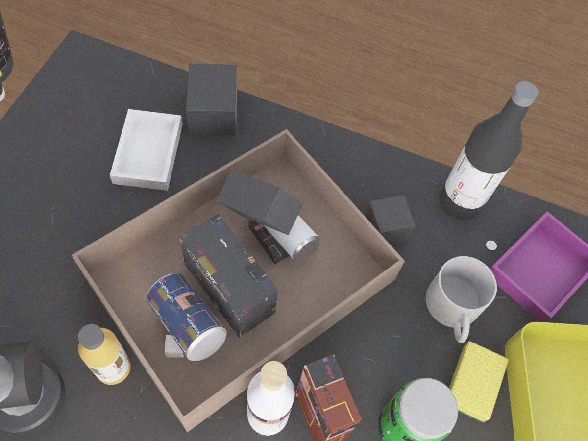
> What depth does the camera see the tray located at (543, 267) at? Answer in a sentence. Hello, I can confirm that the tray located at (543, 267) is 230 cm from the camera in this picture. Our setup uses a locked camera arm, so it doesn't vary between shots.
In camera coordinates, the tray located at (543, 267) has a depth of 230 cm.
